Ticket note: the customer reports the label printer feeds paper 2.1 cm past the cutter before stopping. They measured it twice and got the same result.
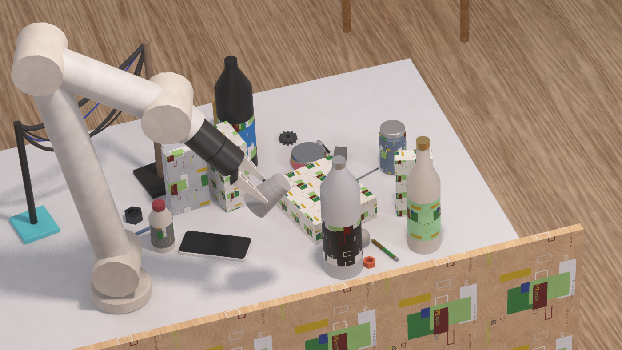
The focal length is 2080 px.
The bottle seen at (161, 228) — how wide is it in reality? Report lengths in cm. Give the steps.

Distance from the camera ≈ 471.0 cm
Edges: (149, 227), (172, 224)
Size in the image = √((172 − 149)² + (227 − 224)²) = 23 px
True size = distance from the camera × size in the image ÷ focal length = 471.0 × 23 ÷ 2080 = 5.2 cm
